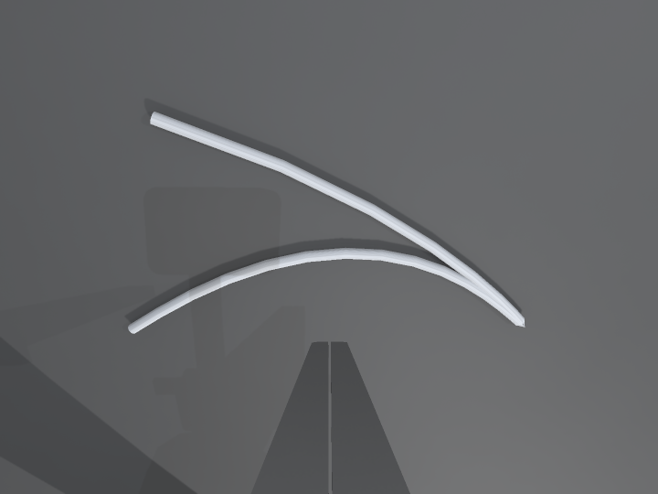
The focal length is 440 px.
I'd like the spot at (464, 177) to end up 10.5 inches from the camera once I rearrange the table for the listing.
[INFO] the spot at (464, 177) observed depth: 9.7 inches
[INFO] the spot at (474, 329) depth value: 11.7 inches
